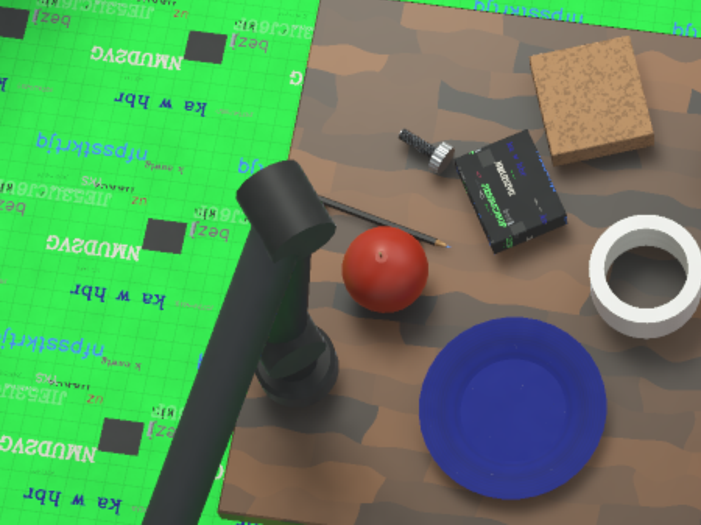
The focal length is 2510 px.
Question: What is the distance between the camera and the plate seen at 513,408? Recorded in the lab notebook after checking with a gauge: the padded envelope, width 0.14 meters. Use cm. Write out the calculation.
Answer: Physical size ≈ 16.5 cm
Opposite edges: (419, 408), (605, 408)
Size in pixels = 605 − 419 = 186 px
Distance from the camera = focal length × physical size / size in pixels = 2510 × 16.5 / 186 = 222.7 cm
